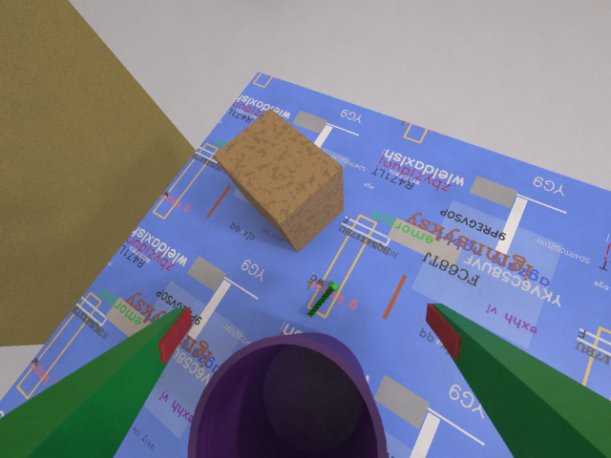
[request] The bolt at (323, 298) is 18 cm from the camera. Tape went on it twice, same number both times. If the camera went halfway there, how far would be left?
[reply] That would be 9 cm.
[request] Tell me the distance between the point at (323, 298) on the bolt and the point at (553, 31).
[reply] The Euclidean distance from the point at (323, 298) on the bolt to the point at (553, 31) measures 162.1 cm.
